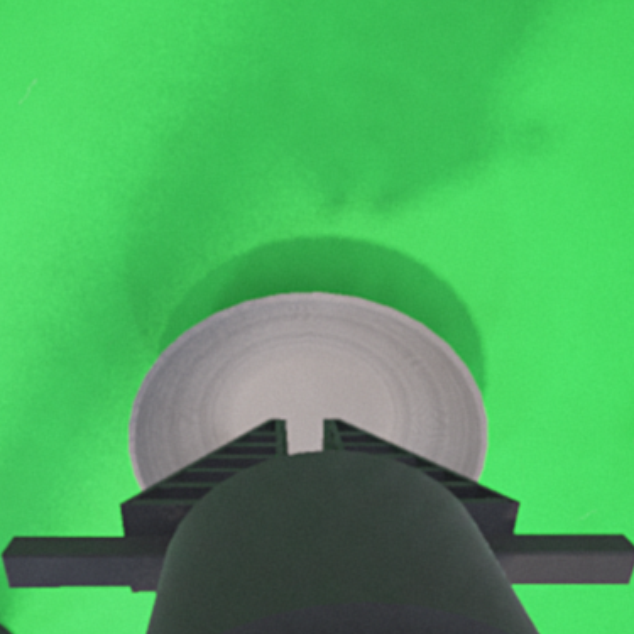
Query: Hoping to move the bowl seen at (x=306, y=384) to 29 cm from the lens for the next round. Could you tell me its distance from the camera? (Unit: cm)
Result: 26
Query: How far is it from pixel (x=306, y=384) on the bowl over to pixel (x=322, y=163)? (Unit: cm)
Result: 11
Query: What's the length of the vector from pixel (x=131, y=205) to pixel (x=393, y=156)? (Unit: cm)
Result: 12
